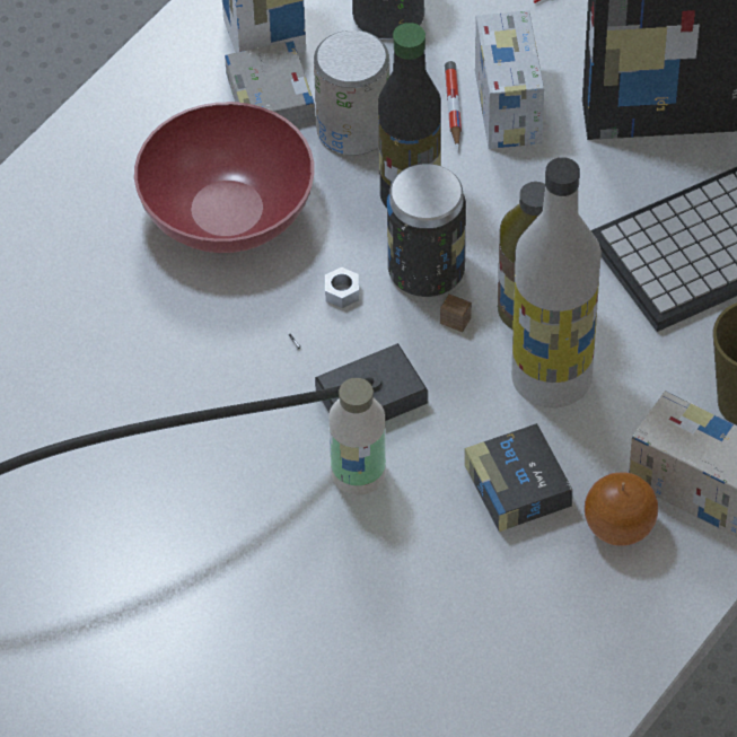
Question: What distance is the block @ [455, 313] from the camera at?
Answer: It's about 3.02 m away.

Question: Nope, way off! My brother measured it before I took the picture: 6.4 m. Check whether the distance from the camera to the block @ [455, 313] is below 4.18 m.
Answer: no

